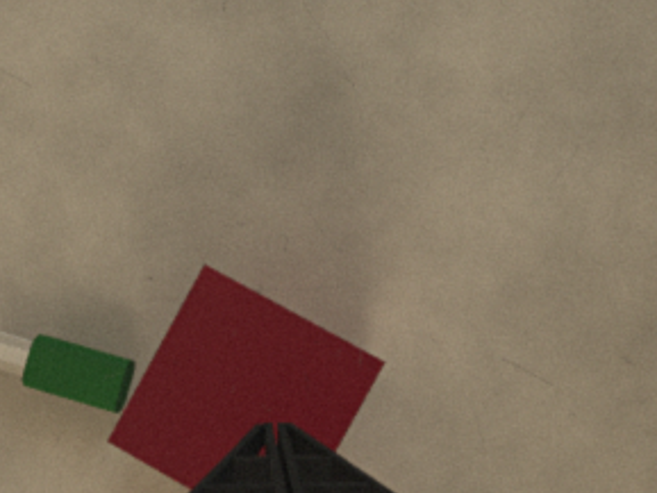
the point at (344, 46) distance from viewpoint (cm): 26.2
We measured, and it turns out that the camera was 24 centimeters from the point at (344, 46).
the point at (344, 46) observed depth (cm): 24
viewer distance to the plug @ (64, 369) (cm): 20.8
